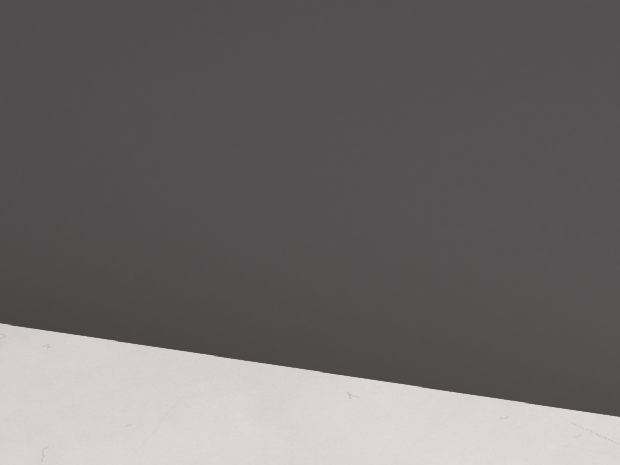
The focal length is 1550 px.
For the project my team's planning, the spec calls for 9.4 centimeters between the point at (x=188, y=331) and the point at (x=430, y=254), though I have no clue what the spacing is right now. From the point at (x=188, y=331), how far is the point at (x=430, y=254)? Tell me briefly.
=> Just about 7.1 centimeters.
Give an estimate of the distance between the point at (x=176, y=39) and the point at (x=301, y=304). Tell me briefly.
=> Roughly 7.5 centimeters in a straight line.
